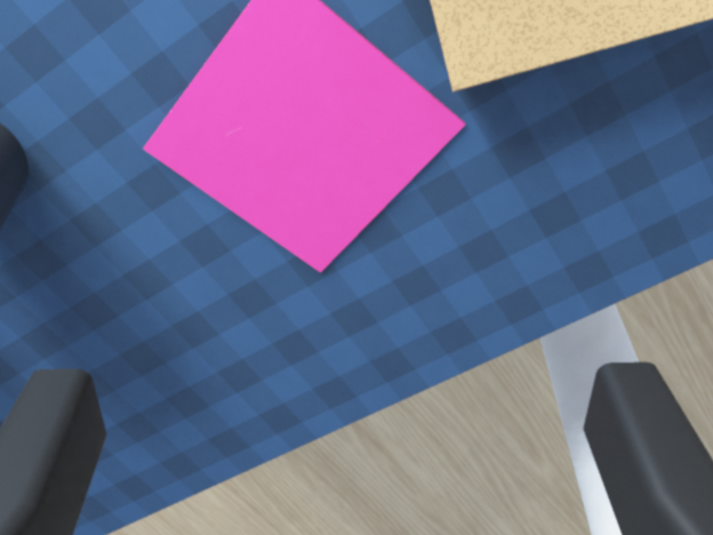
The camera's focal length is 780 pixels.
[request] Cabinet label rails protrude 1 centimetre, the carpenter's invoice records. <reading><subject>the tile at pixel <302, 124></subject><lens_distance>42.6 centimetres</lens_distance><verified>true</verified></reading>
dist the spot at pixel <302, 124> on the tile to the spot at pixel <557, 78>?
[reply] 13.7 centimetres
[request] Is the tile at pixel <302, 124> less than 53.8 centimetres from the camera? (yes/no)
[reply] yes
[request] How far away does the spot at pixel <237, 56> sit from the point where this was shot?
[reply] 40.7 centimetres
